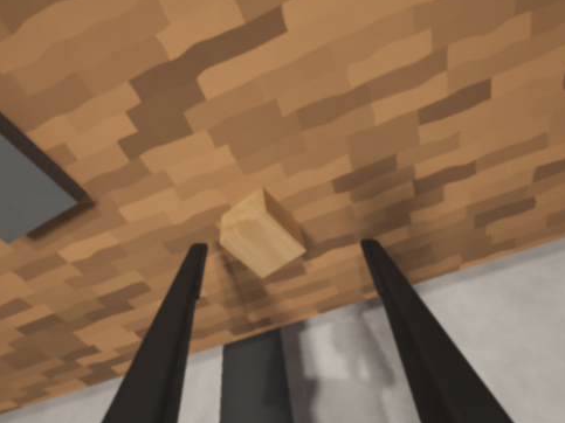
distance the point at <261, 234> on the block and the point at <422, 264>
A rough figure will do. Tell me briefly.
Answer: Straight line: 13 cm.
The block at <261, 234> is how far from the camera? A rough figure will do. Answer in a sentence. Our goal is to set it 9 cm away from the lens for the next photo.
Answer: The camera is 14 cm from the block at <261, 234>.
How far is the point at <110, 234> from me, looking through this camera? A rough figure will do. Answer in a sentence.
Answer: It's 15 cm away.
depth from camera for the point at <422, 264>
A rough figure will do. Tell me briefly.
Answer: 20 cm, roughly.
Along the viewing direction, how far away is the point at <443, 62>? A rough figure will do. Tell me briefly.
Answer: Looks like 12 cm.
